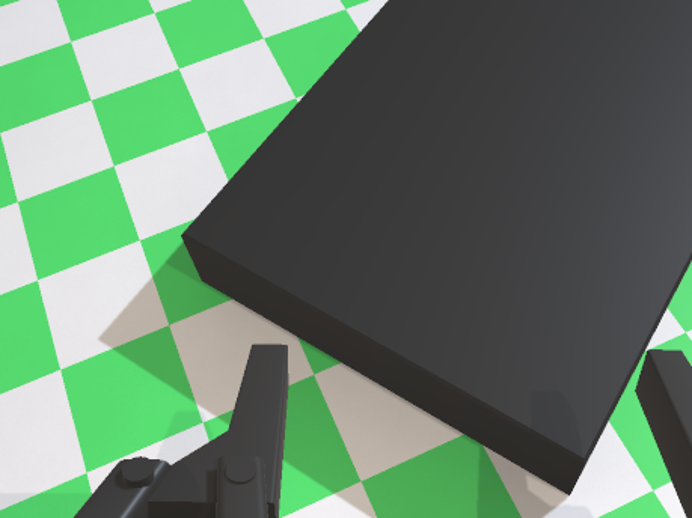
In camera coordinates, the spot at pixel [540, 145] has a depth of 23.1 centimeters.
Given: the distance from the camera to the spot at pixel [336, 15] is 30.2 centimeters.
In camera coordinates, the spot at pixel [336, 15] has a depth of 30.2 centimeters.
